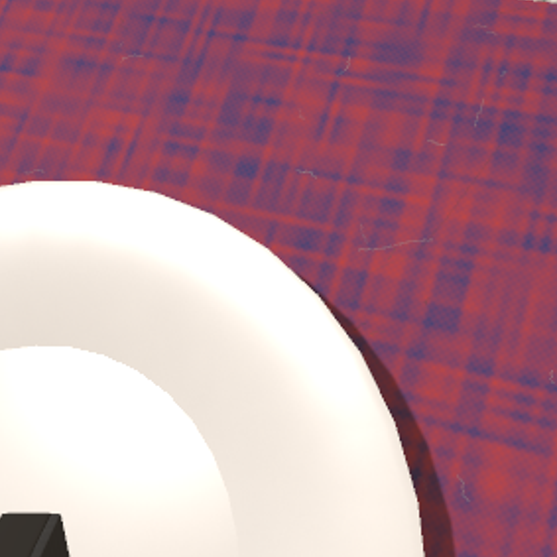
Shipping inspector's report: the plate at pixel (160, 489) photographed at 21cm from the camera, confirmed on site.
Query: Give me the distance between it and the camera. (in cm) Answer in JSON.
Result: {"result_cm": 21}
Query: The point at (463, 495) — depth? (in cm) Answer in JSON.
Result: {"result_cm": 19.4}
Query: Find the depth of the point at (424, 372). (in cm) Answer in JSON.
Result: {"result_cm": 20.7}
